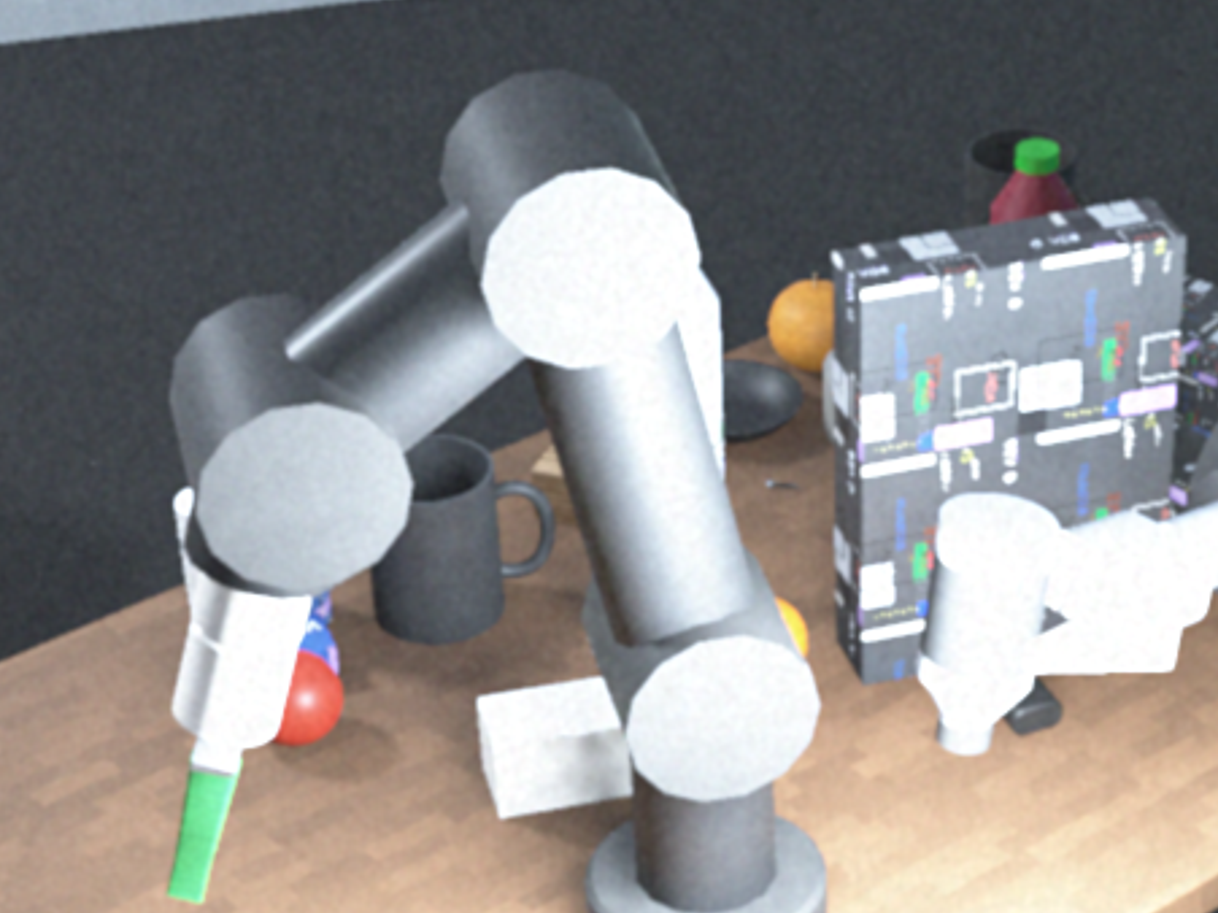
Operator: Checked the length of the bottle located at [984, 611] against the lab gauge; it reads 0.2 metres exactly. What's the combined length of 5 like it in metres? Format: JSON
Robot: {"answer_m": 1}
